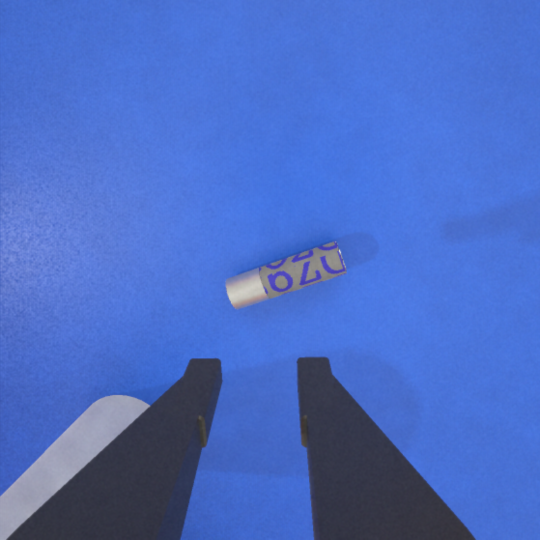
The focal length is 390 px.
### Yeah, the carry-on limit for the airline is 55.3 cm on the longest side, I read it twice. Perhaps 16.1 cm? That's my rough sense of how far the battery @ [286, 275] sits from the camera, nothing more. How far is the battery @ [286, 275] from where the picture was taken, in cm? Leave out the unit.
15.9

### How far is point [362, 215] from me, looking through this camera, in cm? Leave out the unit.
16.3

